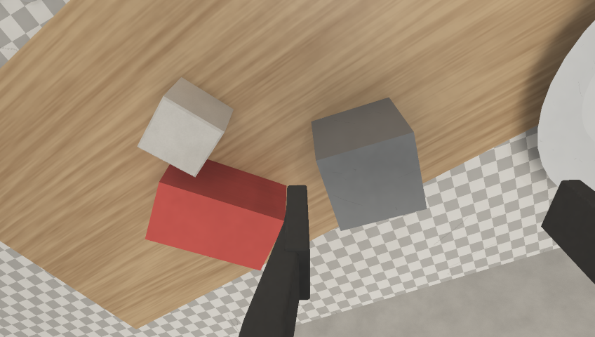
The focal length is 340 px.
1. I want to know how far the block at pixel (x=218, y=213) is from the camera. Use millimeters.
Along the camera's viewing axis, the block at pixel (x=218, y=213) is 197 mm out.
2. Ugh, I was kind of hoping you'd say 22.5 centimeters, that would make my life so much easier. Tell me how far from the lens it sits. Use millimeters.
The distance from the camera to the block at pixel (x=218, y=213) is 197 mm.
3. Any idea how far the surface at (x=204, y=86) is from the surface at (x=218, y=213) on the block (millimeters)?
Measured in 3D, the distance from the surface at (x=218, y=213) on the block to the surface at (x=204, y=86) is 74 mm.
